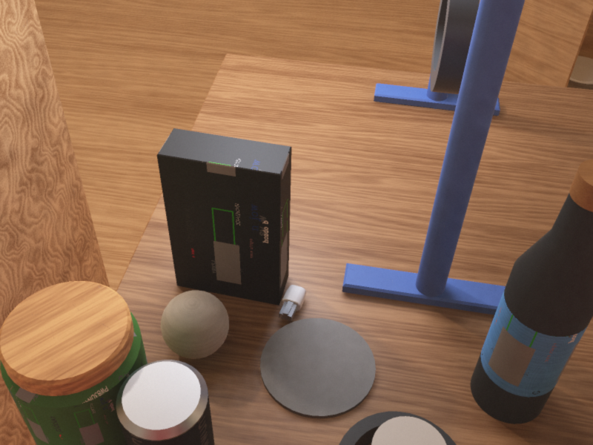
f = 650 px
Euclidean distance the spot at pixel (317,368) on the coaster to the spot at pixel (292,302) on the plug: 6.8 cm
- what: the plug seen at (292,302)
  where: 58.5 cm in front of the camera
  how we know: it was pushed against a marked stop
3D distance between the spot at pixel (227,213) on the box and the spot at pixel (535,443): 30.2 cm
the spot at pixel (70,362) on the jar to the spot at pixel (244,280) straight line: 22.8 cm
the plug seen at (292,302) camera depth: 58.5 cm
